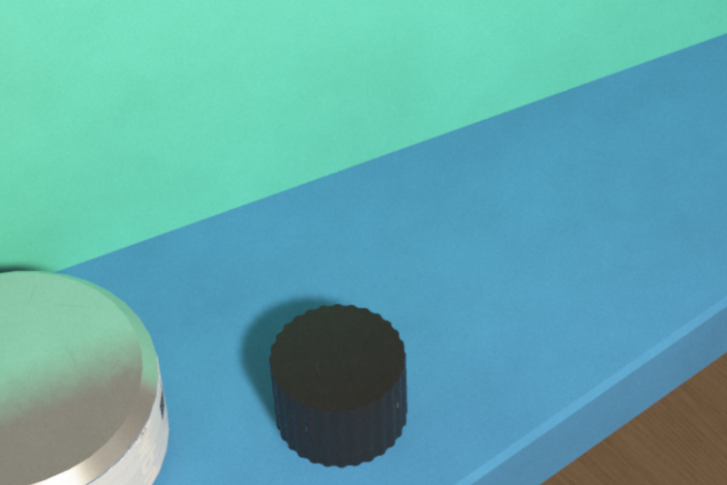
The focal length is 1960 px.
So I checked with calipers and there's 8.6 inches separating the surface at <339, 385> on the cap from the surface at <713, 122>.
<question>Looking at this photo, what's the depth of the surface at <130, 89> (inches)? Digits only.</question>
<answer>27.9</answer>
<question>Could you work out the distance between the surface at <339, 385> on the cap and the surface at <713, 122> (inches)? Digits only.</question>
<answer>8.6</answer>
